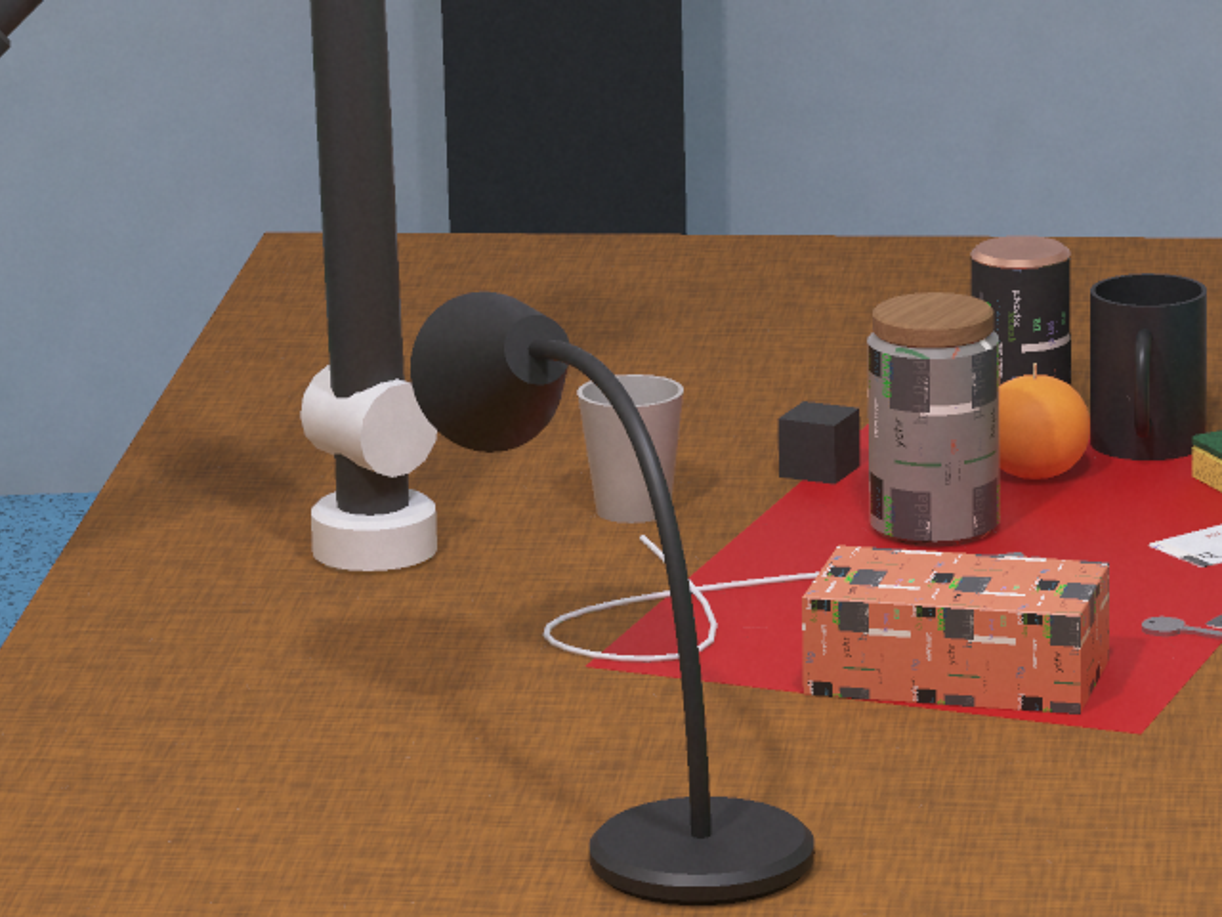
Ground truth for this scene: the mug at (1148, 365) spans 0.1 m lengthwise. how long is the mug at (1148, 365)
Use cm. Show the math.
Real size = 10.0 cm (given)
No estimate is needed, so the answer is 10.0 cm.
